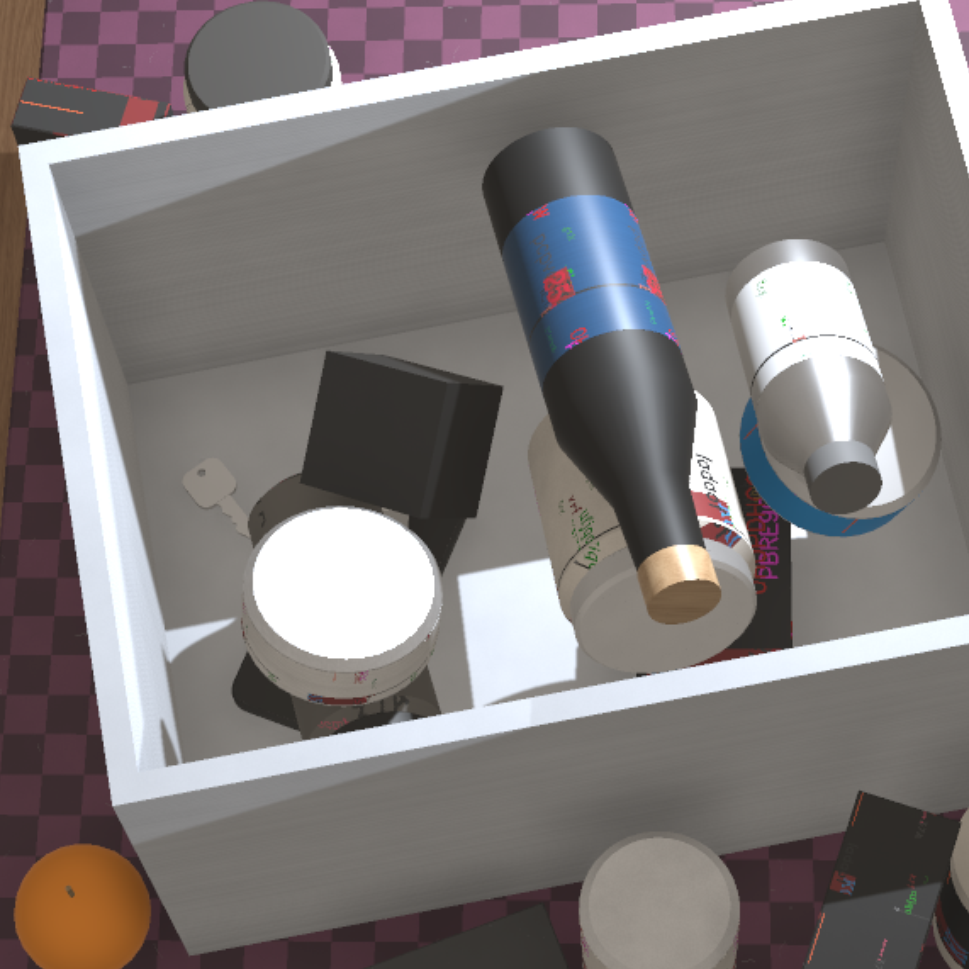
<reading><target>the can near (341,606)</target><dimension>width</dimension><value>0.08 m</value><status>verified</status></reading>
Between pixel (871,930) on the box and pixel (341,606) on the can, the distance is 0.25 m.
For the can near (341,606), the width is 0.08 m.
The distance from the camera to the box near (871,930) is 1.17 m.
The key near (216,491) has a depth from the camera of 1.43 m.
